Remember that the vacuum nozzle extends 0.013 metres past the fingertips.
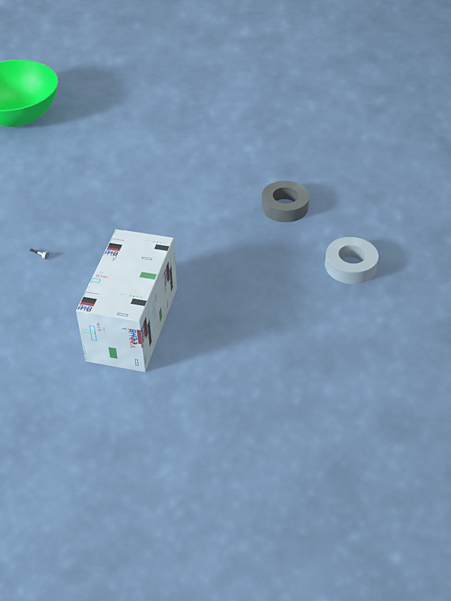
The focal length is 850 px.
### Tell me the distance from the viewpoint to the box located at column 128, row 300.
0.847 metres

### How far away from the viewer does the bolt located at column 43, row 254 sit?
0.998 metres

